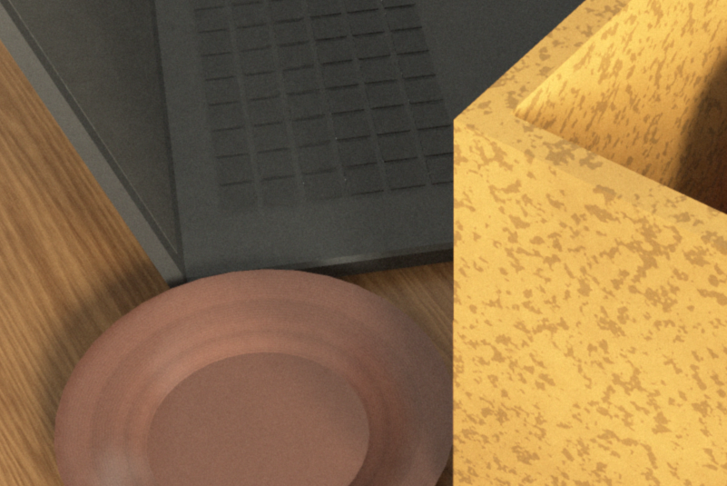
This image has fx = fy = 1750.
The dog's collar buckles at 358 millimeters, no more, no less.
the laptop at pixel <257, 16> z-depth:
881 millimeters
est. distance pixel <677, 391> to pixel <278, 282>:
264 millimeters
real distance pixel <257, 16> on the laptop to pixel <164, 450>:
270 millimeters
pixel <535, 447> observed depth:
579 millimeters
